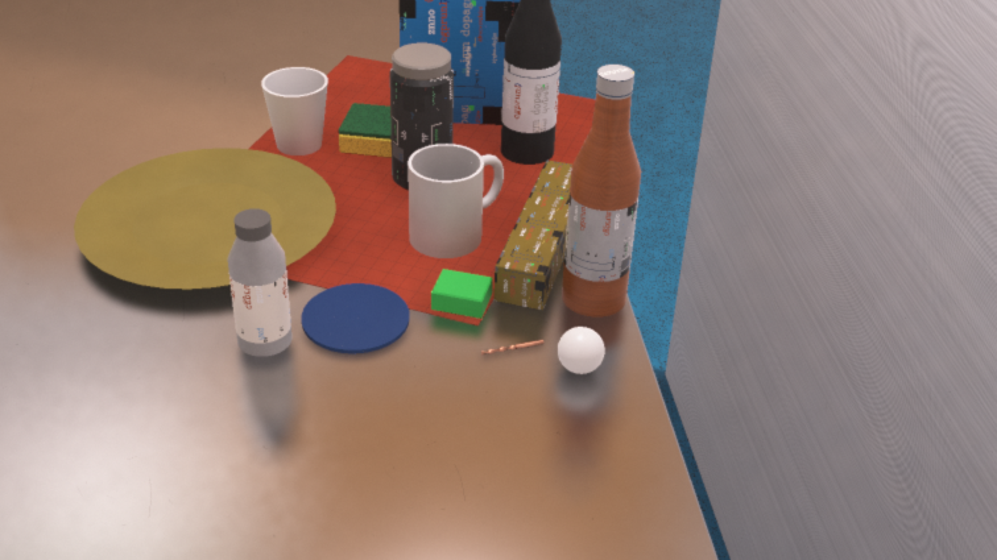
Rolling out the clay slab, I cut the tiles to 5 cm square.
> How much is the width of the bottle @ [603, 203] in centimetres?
5.7 centimeters
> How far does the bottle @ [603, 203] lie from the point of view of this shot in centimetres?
99.6 centimeters
